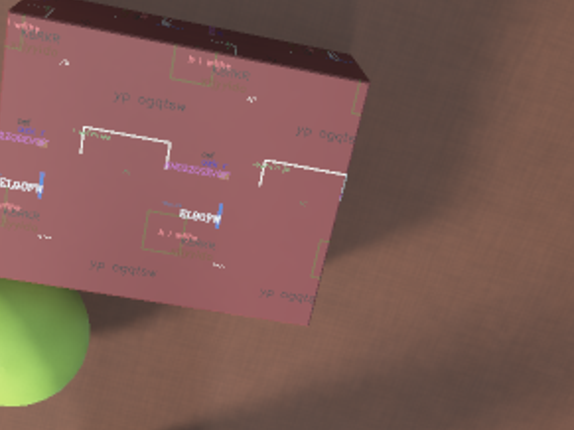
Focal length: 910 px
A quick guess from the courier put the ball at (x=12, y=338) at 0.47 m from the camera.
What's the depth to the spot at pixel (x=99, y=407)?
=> ~0.471 m
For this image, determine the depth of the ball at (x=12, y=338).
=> ~0.382 m
